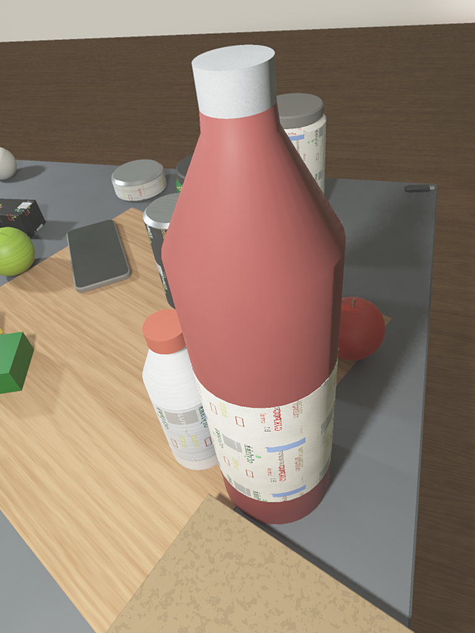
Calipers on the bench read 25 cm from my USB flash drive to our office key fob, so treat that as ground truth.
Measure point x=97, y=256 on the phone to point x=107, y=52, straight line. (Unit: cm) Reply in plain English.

Point x=97, y=256 on the phone and point x=107, y=52 are 464 cm apart.

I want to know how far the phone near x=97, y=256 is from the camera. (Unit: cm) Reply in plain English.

Seen from the camera, the phone near x=97, y=256 lies at a depth of 62 cm.

